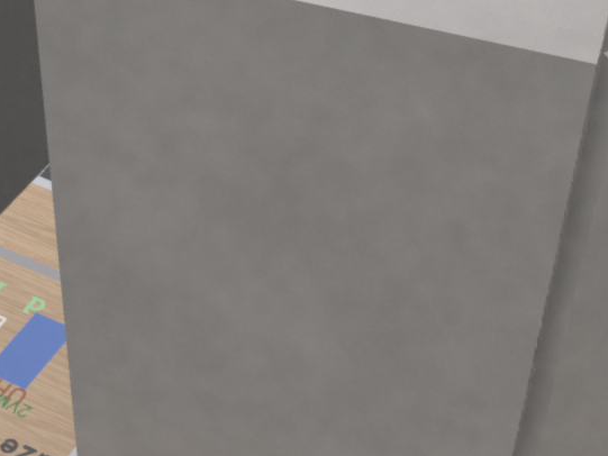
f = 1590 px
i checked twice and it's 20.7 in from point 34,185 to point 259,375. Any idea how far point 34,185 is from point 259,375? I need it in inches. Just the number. 20.7
